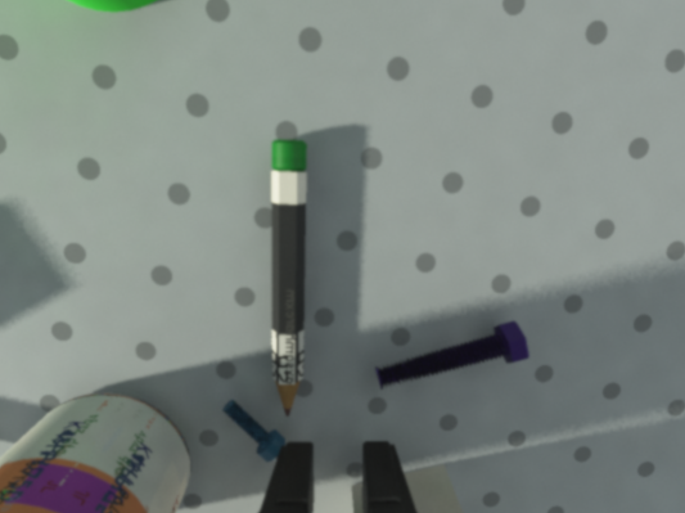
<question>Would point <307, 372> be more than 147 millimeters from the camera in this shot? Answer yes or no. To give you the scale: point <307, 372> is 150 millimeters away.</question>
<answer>yes</answer>
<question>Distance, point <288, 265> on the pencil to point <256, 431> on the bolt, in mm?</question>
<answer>roughly 61 millimeters</answer>
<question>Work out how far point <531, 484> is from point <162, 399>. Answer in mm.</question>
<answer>roughly 142 millimeters</answer>
